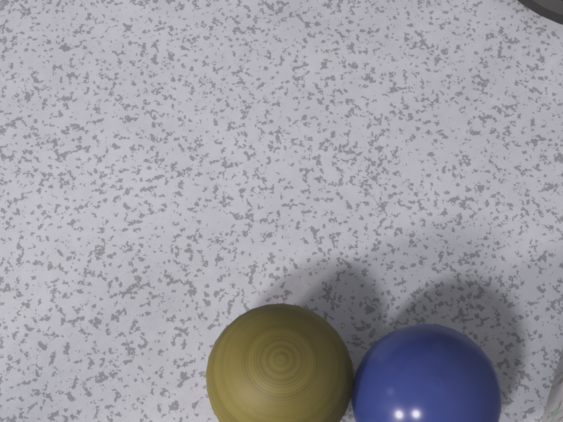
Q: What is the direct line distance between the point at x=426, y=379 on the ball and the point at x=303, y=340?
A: 54 millimetres
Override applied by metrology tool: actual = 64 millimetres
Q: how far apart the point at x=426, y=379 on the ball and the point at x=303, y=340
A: 64 millimetres
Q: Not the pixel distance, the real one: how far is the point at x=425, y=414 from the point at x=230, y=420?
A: 99 millimetres
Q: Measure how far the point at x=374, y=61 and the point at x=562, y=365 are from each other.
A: 231 millimetres
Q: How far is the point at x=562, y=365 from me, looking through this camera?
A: 551 millimetres
